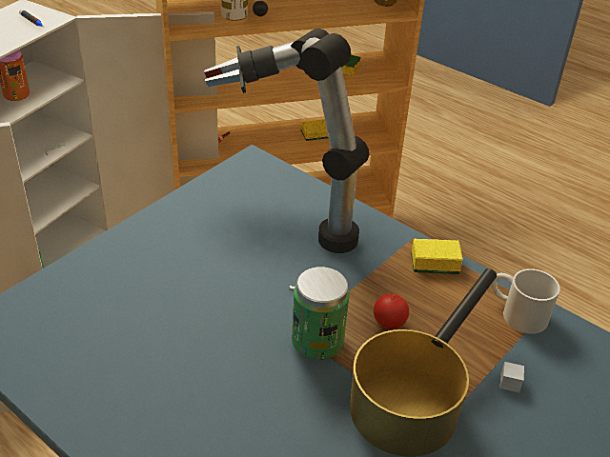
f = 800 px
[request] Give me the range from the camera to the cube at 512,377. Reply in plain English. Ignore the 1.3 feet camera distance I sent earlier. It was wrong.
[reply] That's 4.2 feet.
